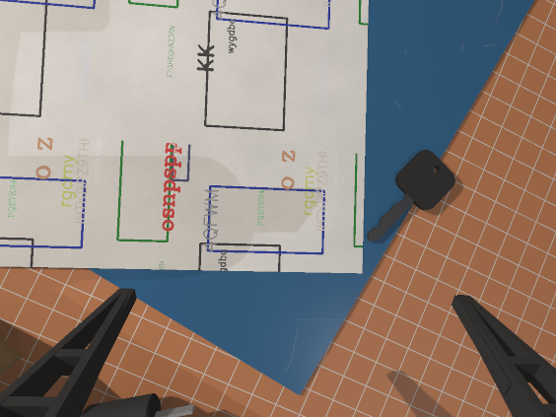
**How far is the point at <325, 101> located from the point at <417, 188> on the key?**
0.069 metres.

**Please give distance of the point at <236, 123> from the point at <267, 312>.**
0.102 metres.

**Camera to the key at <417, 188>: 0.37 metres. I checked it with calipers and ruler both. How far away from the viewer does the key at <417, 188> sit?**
0.37 metres.

